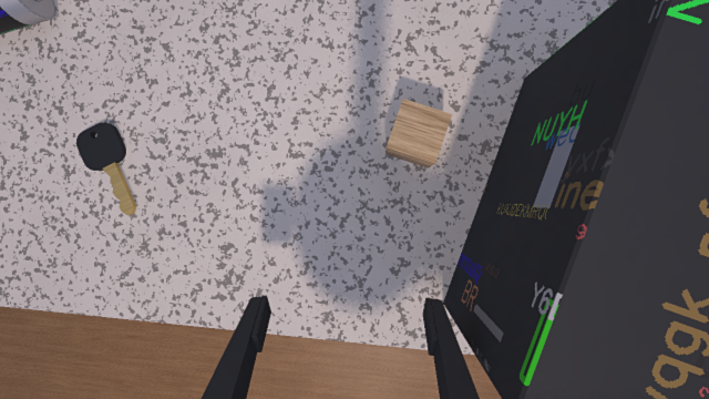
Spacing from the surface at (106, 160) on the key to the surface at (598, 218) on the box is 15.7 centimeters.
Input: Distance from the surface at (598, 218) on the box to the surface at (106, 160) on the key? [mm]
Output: 157 mm
